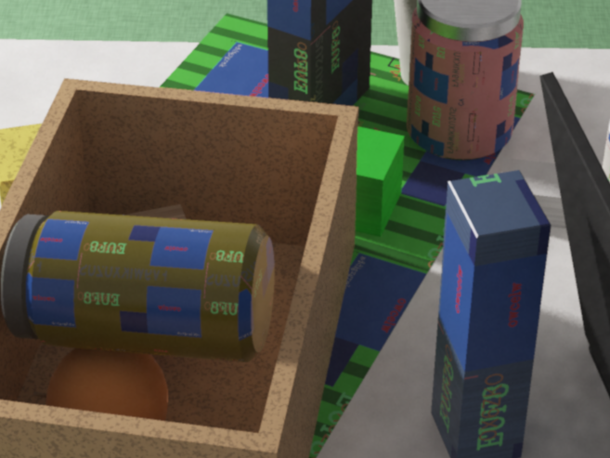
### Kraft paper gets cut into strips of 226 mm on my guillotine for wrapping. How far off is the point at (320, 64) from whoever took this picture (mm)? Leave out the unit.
1158

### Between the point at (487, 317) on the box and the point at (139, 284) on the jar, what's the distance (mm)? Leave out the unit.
193

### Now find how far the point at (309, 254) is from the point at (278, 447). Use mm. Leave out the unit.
149

